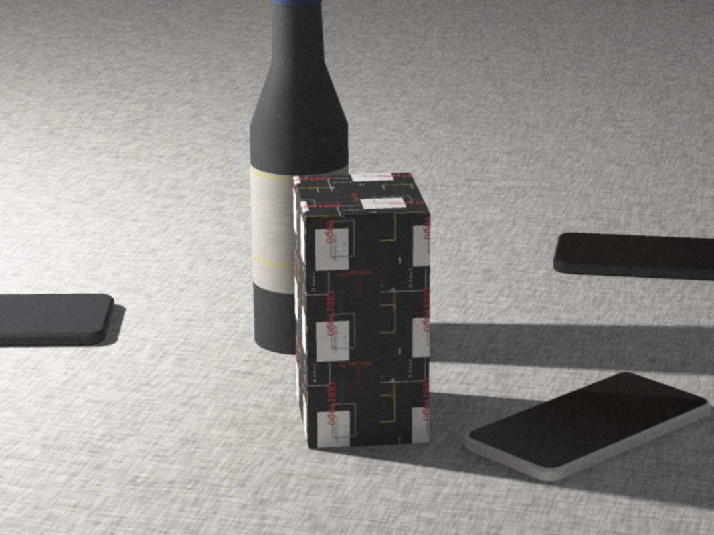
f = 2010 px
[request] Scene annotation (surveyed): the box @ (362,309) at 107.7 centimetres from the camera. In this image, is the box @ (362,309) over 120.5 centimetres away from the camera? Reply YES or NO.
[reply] NO
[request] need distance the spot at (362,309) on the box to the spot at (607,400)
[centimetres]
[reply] 16.3 centimetres
